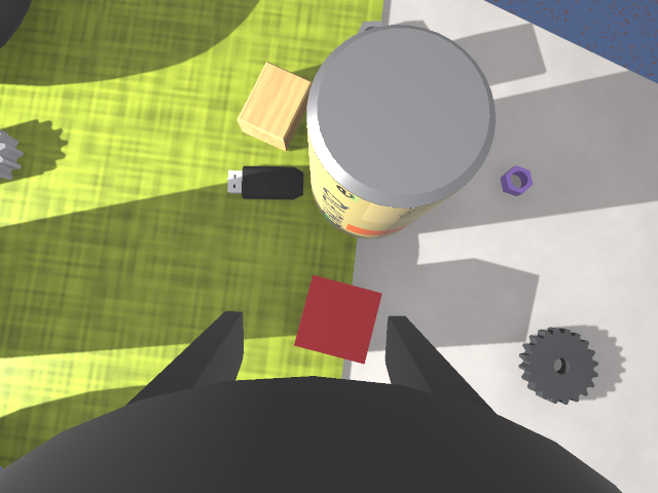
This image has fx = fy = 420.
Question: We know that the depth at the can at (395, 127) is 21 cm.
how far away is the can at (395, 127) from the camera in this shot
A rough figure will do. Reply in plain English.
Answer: That's 21 cm.

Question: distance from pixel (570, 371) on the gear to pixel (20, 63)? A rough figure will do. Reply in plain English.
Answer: 52 cm

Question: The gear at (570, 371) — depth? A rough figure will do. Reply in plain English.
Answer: 34 cm from the camera.

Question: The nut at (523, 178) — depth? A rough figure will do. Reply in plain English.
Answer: That's 36 cm.

